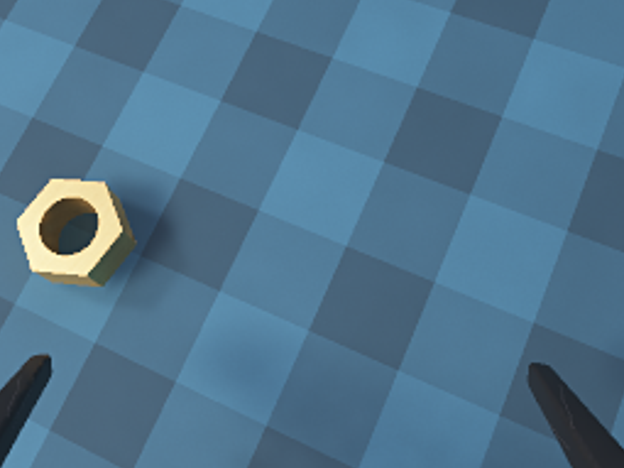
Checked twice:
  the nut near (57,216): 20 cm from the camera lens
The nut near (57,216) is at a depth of 20 cm.
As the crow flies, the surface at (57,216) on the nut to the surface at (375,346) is 9.1 cm.
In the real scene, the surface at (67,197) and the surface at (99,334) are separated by 3.7 cm, point to point.
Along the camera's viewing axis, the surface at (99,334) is 19.7 cm out.
